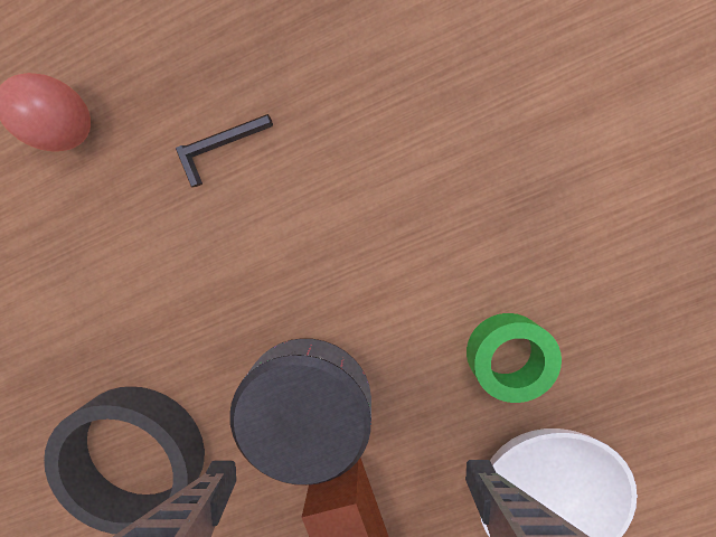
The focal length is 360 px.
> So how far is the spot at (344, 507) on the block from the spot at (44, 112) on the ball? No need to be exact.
Roughly 27 cm
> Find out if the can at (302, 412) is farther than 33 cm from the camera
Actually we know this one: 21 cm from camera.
No
